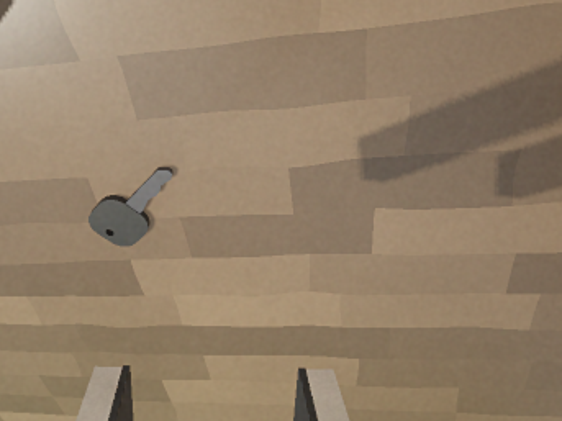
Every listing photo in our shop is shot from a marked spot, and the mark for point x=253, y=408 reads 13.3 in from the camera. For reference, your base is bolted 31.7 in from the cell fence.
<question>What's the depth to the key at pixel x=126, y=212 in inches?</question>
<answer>9 in</answer>
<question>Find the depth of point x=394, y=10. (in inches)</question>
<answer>6.8 in</answer>
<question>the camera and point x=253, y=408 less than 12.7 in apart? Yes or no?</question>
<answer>No</answer>
